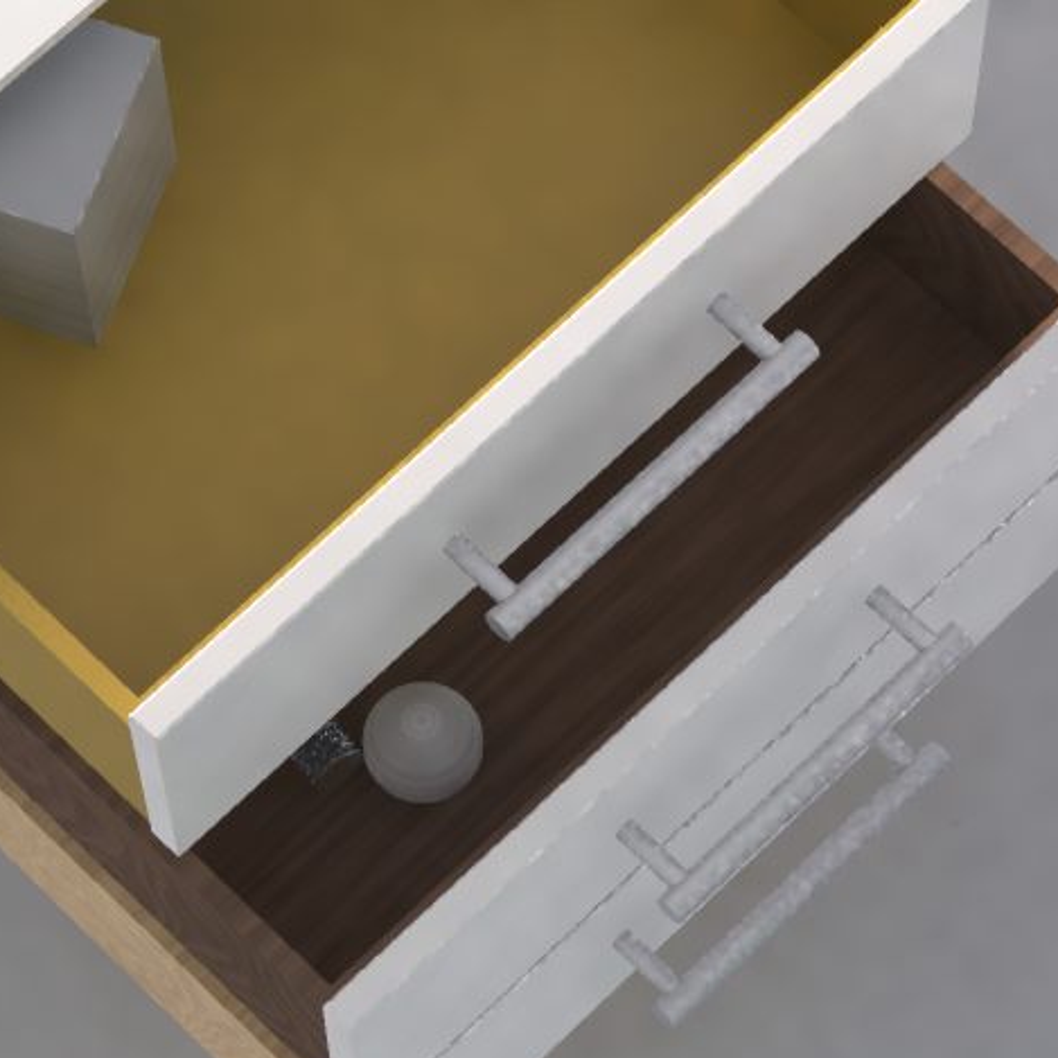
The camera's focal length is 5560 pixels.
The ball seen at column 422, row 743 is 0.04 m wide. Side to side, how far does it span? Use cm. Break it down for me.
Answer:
Actual size = 4.0 cm (as stated)
Answer: 4.0 cm
